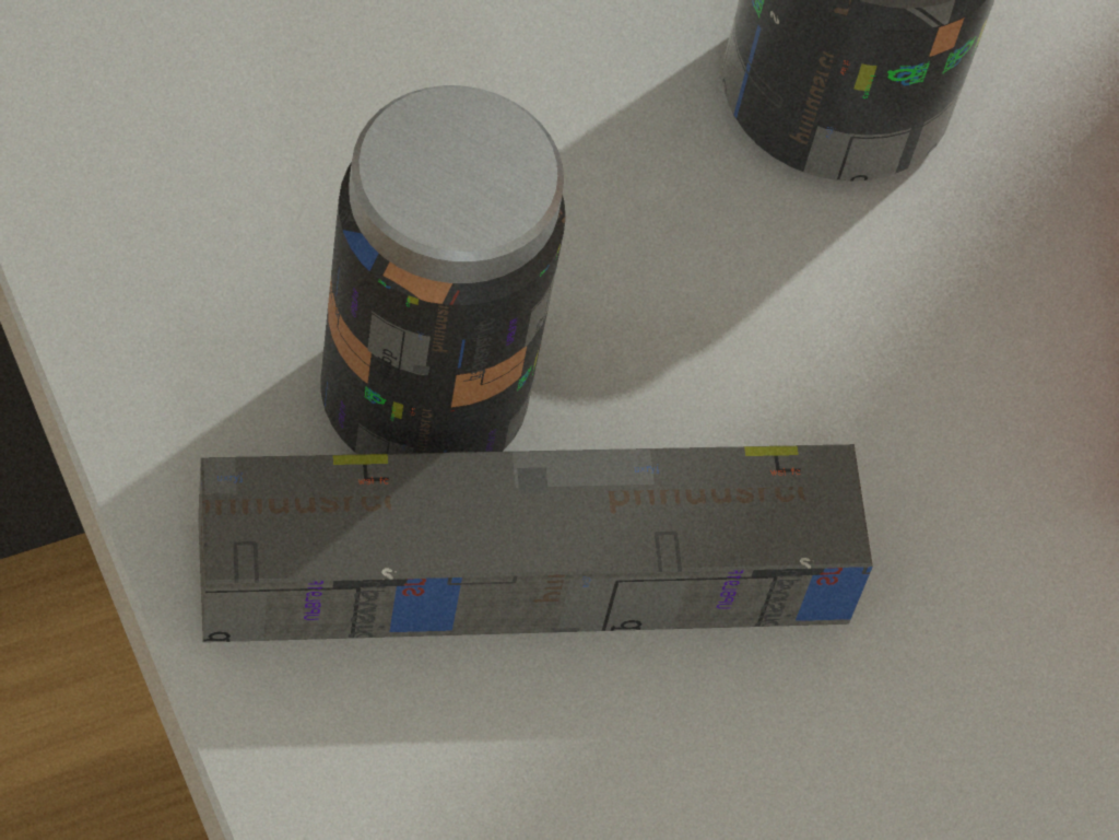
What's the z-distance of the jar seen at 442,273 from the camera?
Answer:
About 35.5 inches from the camera.
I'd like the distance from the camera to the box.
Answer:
Close to 37.4 inches.
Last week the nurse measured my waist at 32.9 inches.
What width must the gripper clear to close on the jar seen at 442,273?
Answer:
I'd say 2.5 inches.
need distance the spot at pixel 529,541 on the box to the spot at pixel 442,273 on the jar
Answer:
Looks like 3.6 inches.
